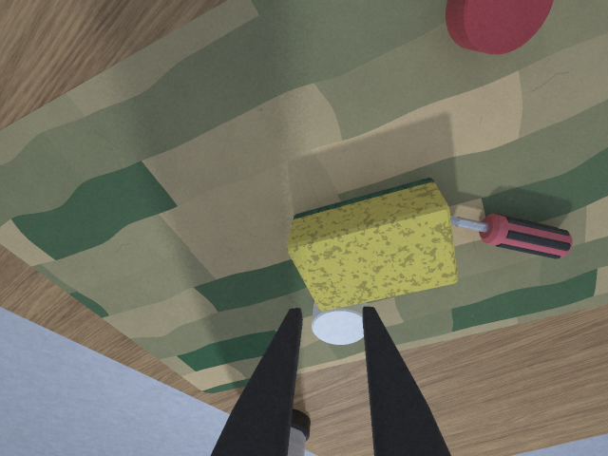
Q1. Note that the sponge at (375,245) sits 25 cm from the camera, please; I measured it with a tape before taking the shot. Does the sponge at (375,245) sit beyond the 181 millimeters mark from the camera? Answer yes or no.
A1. Yes.

